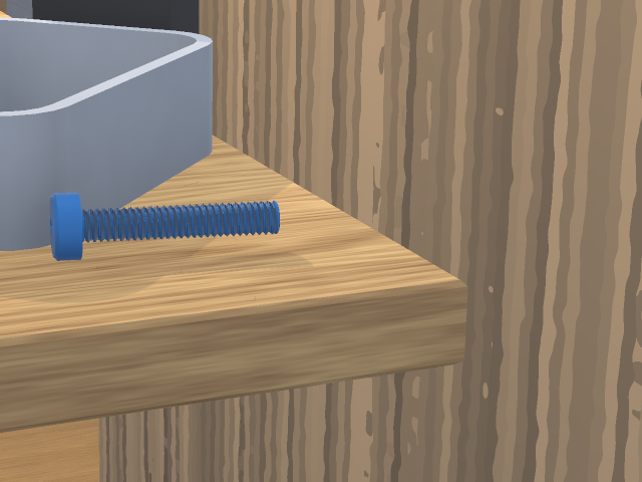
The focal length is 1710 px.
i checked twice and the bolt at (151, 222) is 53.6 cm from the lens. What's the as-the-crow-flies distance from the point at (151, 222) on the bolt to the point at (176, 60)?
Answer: 10.9 cm.
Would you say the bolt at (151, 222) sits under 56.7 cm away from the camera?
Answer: Yes.
